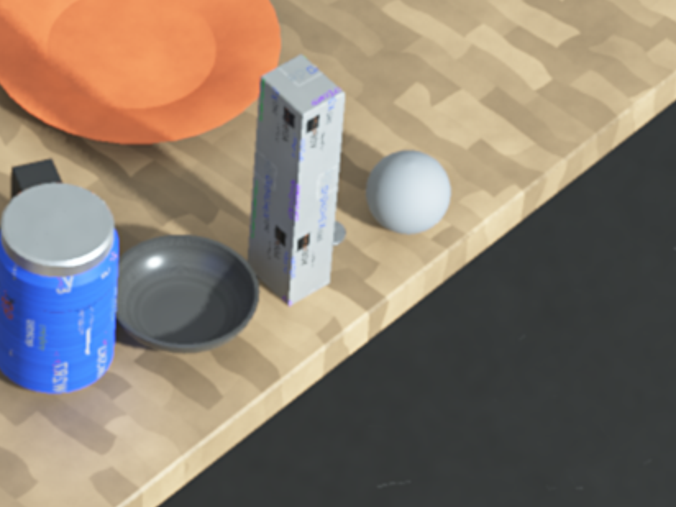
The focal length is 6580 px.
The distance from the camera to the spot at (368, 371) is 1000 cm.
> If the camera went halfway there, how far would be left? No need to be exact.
500 cm
